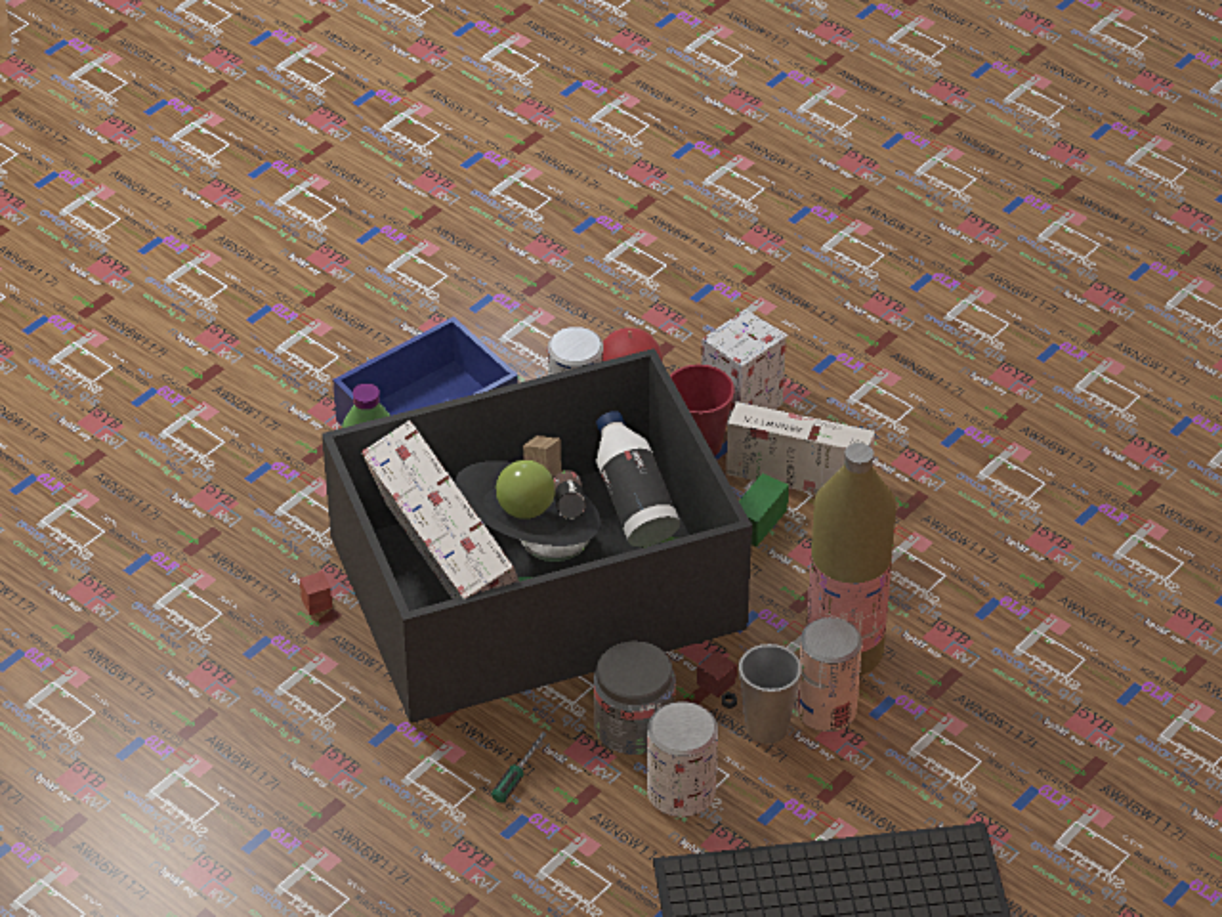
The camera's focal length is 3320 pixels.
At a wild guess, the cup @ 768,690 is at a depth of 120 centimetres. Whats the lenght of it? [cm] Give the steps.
Depth: about 361.4 cm
Edges: (770, 644), (770, 742)
Apparent span = 742 - 644 = 98 px
Actual span = depth * apparent span / focal length = 361.4 * 98 / 3320 = 10.7 cm
